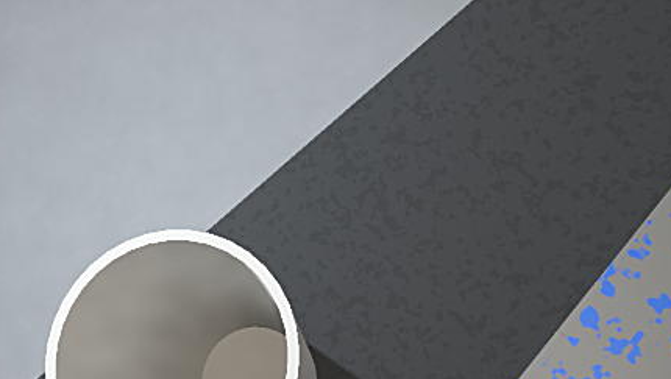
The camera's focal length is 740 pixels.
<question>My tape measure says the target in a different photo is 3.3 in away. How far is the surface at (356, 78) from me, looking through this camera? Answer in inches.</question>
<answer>39.9 in.</answer>
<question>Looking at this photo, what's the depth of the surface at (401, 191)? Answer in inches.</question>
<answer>12.6 in.</answer>
